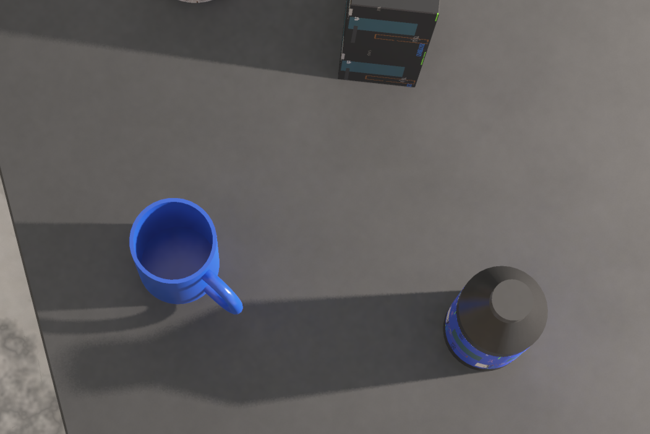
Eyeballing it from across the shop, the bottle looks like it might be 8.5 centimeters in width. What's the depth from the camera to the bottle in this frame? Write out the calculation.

Actual size ≈ 6.4 cm
Edge pixels: (464, 288), (525, 350)
Size in pixels = √((525 - 464)² + (350 - 288)²) = 87 px
Focal length ≈ 1590 px
Depth = focal length × actual size / size in pixels = 1590 × 6.4 / 87 = 117.0 cm
